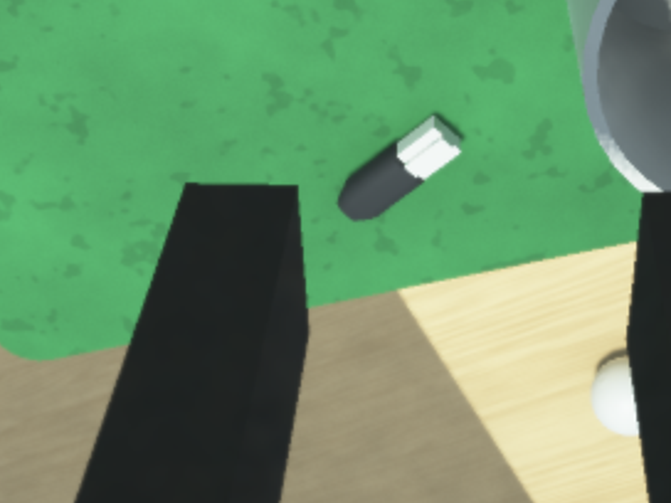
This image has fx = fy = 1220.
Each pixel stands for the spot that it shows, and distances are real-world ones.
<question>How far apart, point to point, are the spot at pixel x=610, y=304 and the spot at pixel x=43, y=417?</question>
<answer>about 1220 millimeters</answer>
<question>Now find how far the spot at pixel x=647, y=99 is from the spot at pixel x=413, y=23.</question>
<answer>about 75 millimeters</answer>
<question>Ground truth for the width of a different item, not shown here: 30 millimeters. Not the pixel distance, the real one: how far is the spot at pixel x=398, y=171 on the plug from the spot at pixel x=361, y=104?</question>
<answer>about 22 millimeters</answer>
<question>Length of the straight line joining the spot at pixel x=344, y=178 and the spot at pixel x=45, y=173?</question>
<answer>about 91 millimeters</answer>
